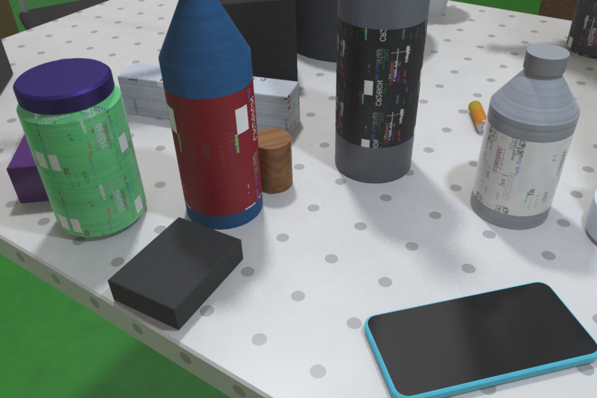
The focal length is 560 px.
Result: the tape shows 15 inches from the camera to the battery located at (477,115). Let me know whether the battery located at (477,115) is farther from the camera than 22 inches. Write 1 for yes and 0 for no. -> 0
